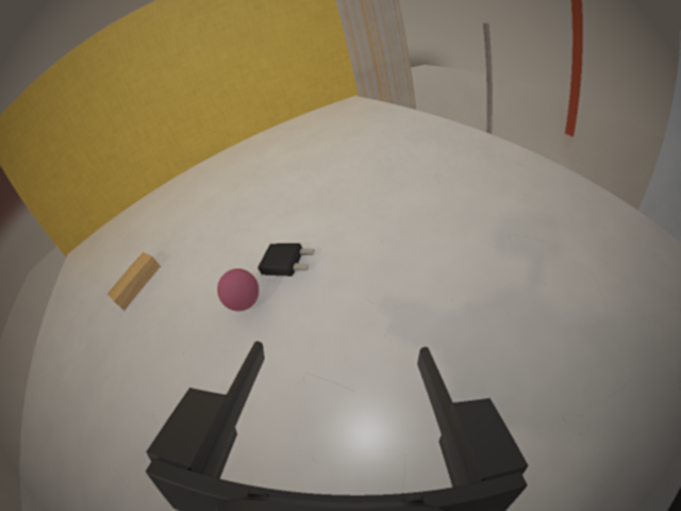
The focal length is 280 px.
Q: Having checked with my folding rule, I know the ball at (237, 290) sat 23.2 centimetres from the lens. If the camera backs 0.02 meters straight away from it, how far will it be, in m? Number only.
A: 0.252
